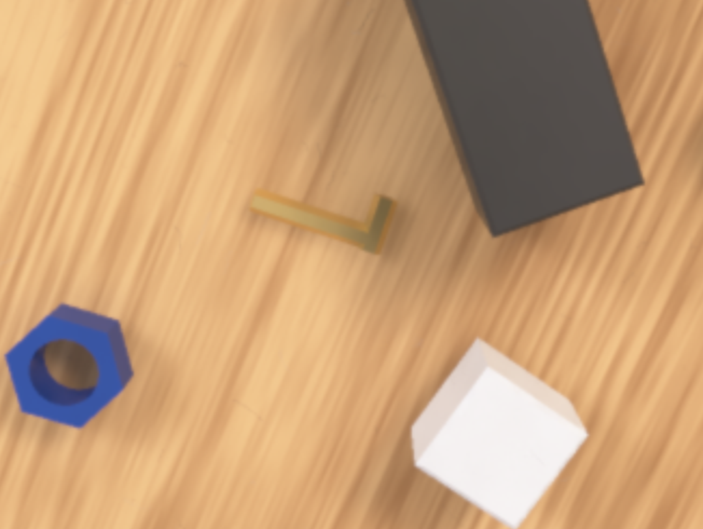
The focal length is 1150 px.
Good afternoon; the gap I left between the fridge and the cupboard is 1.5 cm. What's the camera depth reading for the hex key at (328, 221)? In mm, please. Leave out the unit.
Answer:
286
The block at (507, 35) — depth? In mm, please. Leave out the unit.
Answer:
238
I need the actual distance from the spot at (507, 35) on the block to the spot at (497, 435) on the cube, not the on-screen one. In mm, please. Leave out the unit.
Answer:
93
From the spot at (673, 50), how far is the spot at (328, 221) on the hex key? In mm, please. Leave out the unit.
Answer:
95
